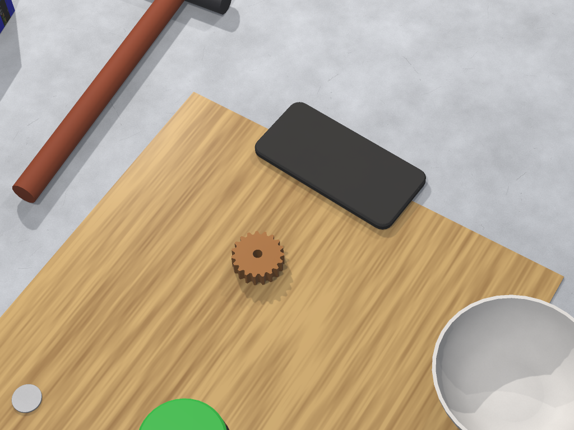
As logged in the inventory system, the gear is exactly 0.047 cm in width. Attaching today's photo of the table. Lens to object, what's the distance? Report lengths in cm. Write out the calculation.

0.047 cm can't be right, so I'll go by the picture.
Physical span ≈ 4.7 cm
Edges: (231, 260), (284, 255)
Span in the image = √((284 - 231)² + (260 - 255)²) = 53 px
Focal length ≈ 1040 px
Depth = focal length · physical span / span in the image = 1040 · 4.7 / 53 = 92.2 cm
